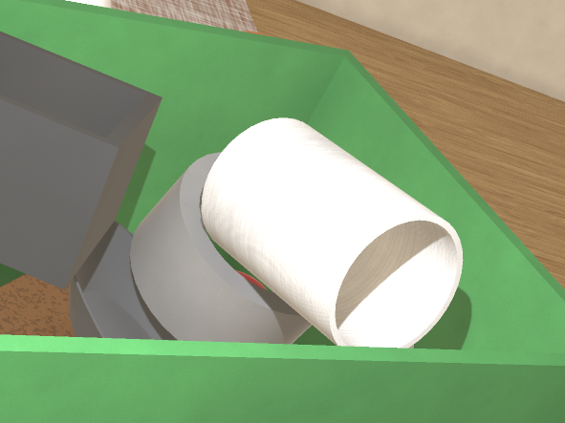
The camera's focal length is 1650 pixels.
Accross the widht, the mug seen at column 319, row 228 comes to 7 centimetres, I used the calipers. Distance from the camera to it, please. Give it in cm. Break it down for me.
Real size ≈ 7.0 cm, as given
Edge pixels: (284, 301), (375, 171)
Apparent size = sqrt((375 - 284)^2 + (301 - 171)^2) = 159 px
Depth = focal length * real size / apparent size = 1650 * 7.0 / 159 = 72.6 cm
